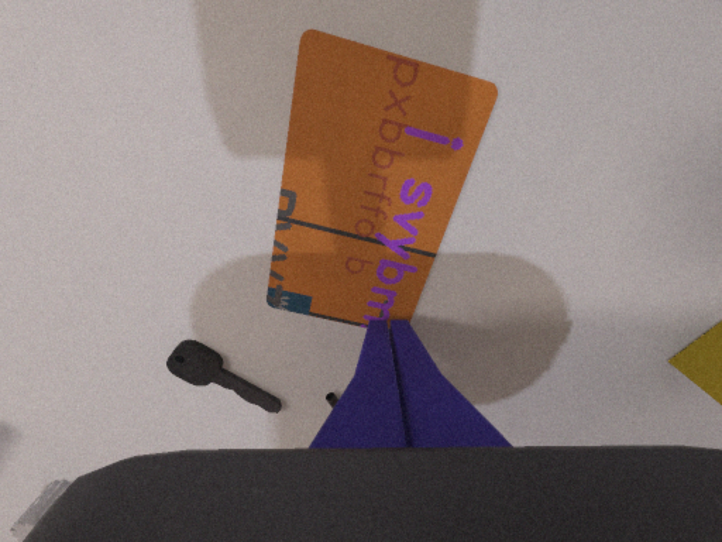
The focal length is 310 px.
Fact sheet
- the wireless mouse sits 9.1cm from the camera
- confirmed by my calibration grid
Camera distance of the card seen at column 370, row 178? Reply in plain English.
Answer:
Its depth is about 9.4cm.
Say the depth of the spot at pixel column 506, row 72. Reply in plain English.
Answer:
Somewhere near 8.2cm.
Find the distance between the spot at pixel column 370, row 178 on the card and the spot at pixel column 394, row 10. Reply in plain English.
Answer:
It's about 4.1cm.
